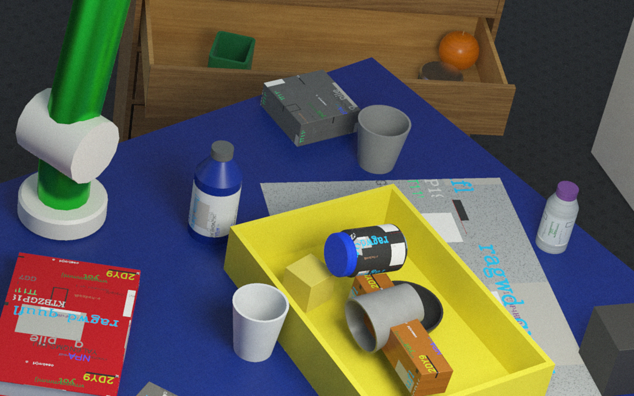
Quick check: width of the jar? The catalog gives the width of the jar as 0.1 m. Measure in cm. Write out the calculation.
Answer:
True span ≈ 10.0 cm (as stated)
Answer: 10.0 cm
